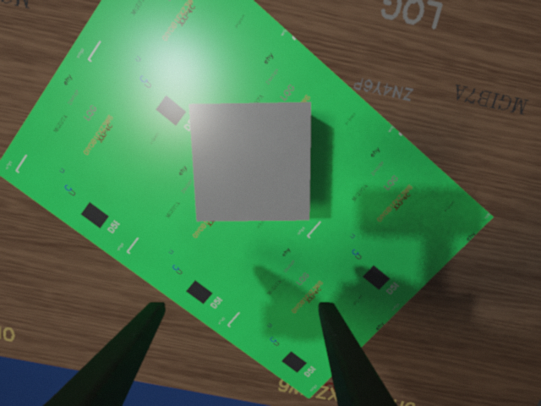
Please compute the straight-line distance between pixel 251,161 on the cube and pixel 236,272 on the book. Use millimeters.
92

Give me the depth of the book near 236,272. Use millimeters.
209

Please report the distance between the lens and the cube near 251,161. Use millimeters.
143

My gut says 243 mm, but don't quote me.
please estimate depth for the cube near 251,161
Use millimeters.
143

